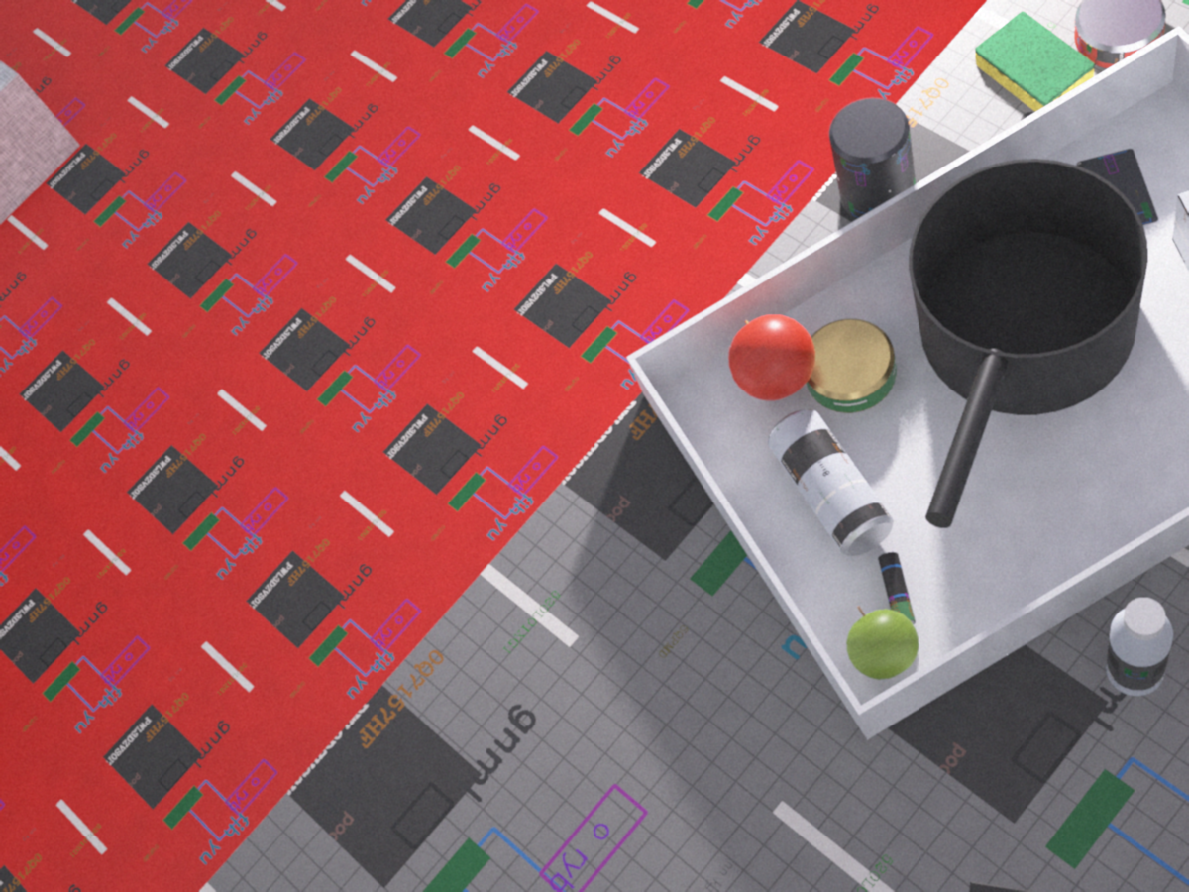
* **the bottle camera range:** 1.24 m
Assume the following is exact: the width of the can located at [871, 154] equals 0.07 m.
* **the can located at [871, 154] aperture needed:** 0.07 m
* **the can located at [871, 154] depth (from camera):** 1.49 m
